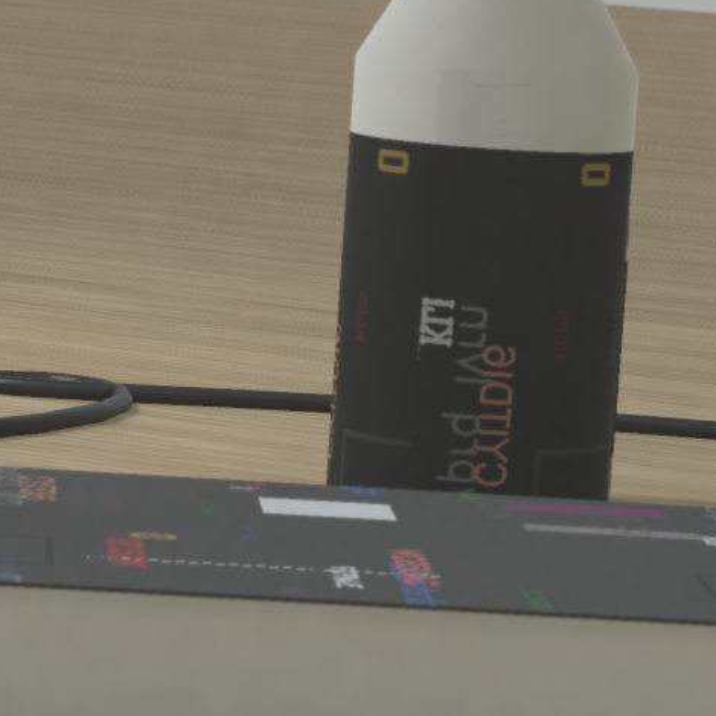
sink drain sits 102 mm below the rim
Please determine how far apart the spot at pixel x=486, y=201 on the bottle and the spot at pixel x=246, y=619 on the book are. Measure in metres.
about 0.208 metres

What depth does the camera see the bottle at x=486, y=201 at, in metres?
about 1.063 metres

